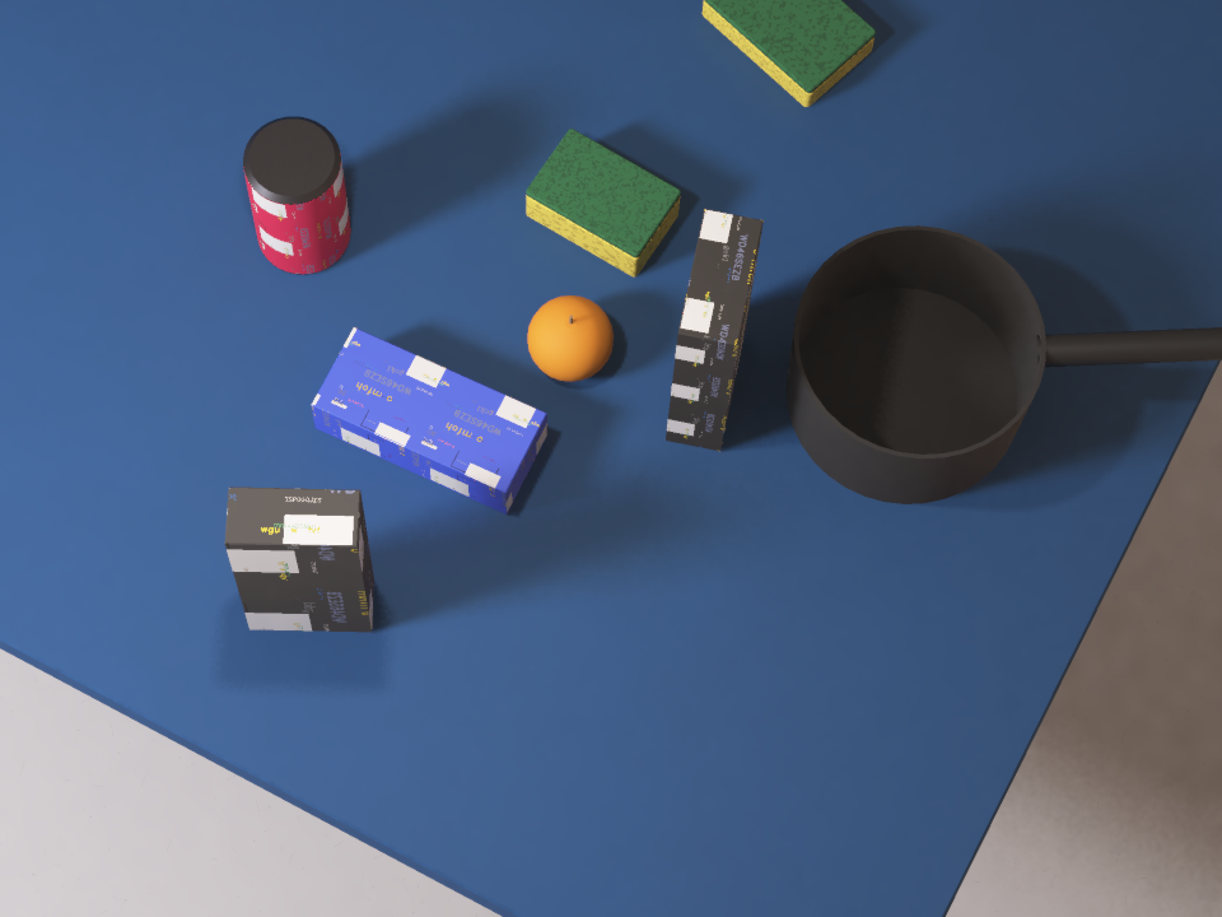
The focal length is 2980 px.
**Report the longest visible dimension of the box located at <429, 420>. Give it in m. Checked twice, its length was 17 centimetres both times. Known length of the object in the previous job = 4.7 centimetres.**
0.17m.

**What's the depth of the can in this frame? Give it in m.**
2.24m.

